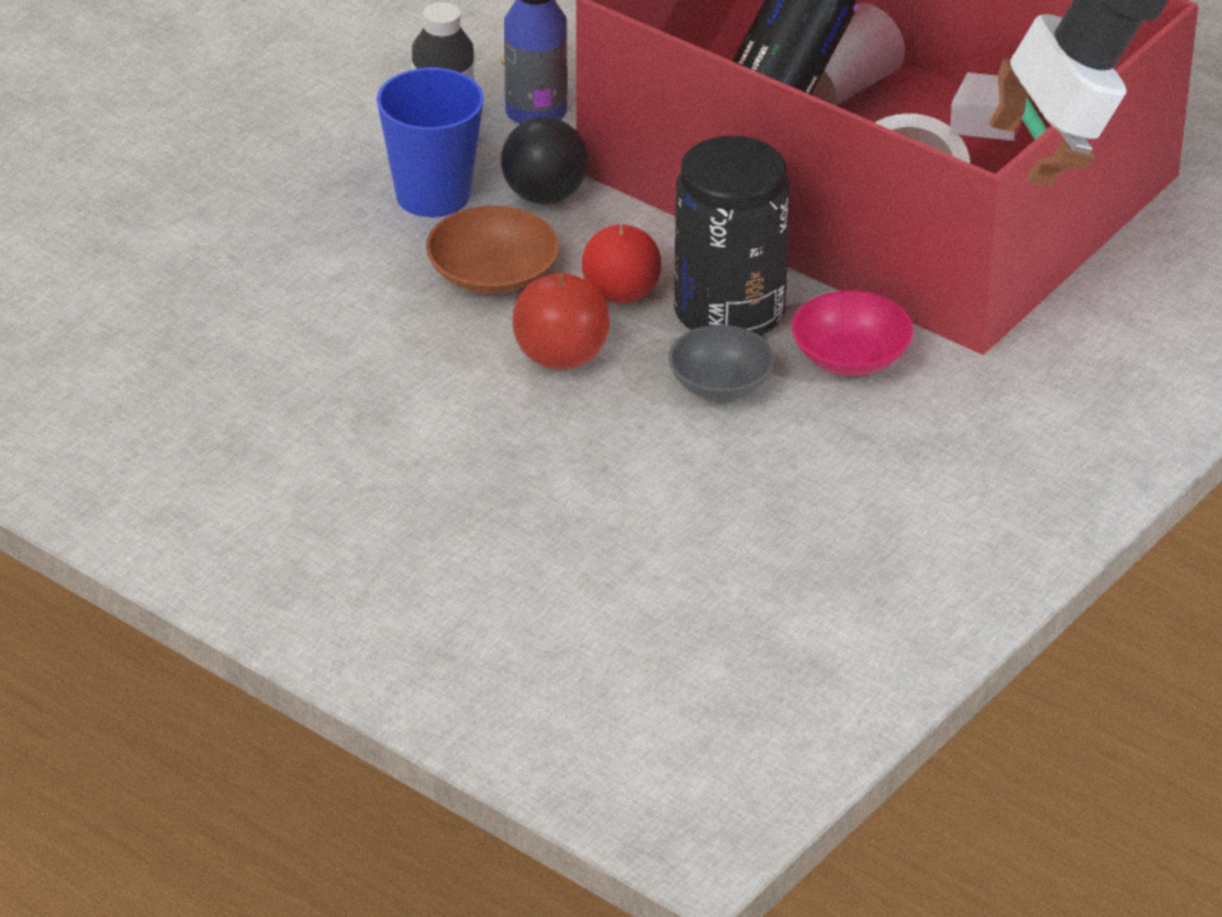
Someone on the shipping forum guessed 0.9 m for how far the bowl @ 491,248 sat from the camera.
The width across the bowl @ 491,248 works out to 0.1 m.
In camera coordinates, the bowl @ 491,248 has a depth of 3.31 m.
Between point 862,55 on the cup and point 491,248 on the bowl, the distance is 0.37 m.
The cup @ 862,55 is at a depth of 3.45 m.
